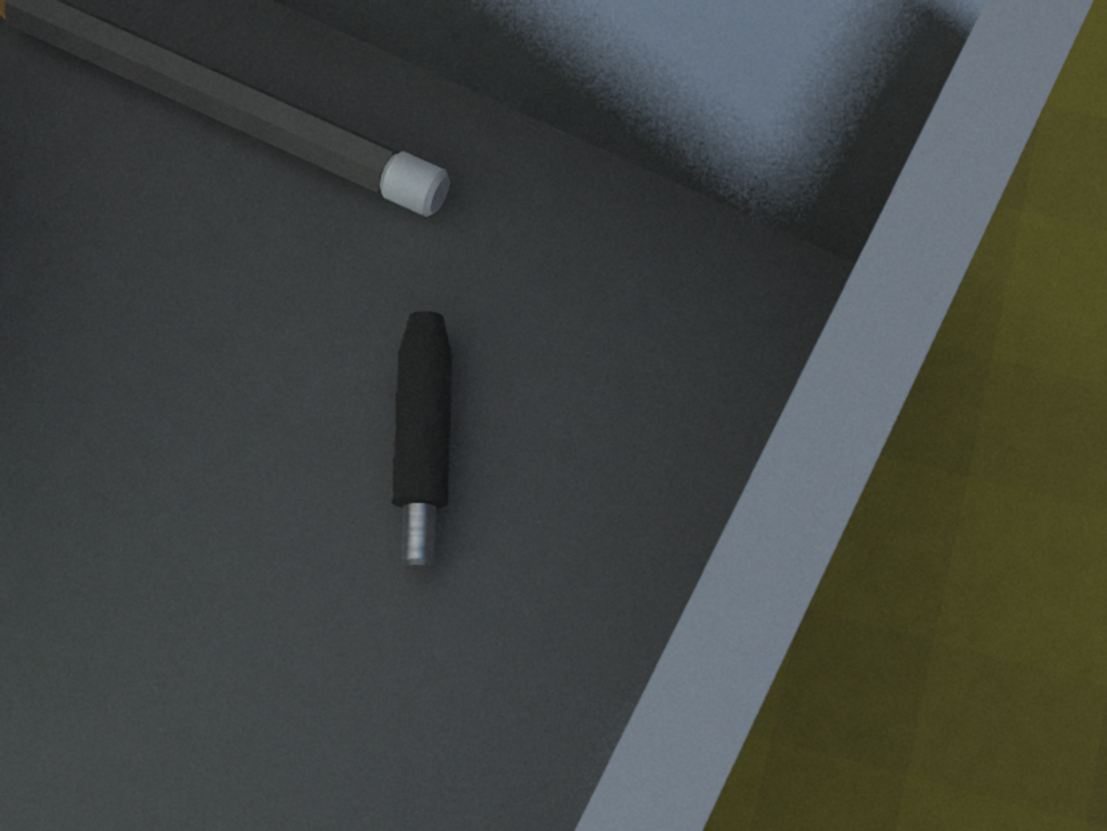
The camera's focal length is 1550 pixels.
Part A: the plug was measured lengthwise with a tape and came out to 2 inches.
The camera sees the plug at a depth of 12 inches.
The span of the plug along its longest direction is 2 inches.
